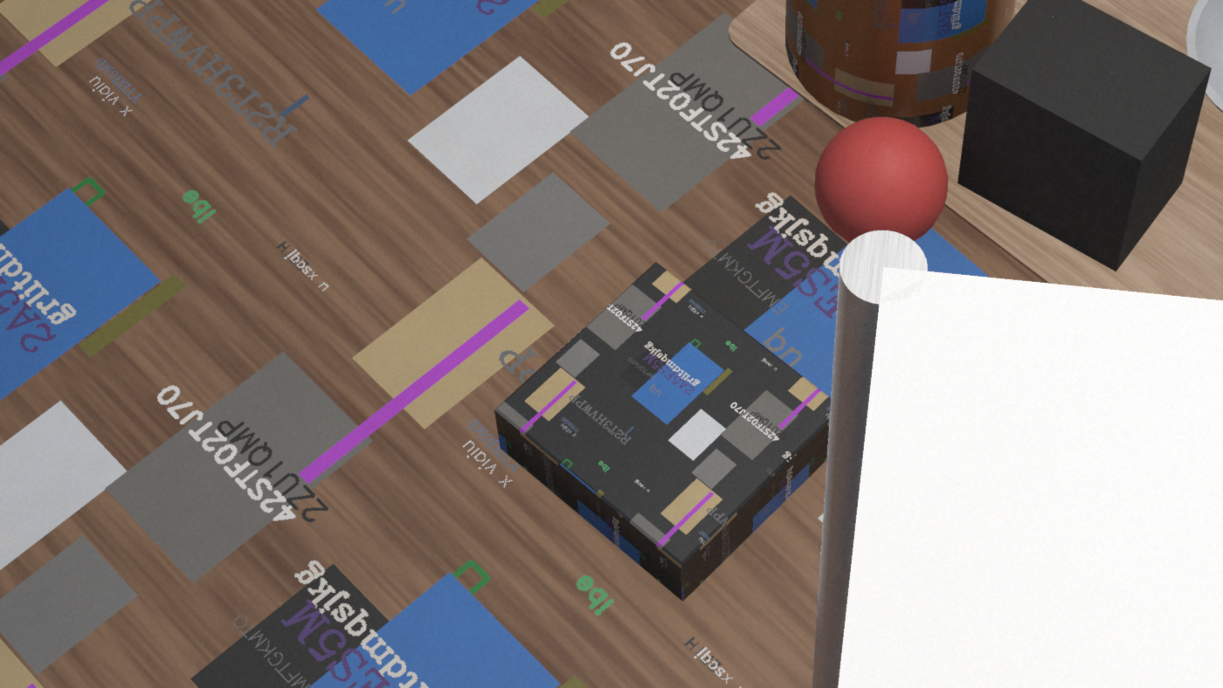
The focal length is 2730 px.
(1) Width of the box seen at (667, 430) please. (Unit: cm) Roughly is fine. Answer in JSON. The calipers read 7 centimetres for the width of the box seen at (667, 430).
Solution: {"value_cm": 7}
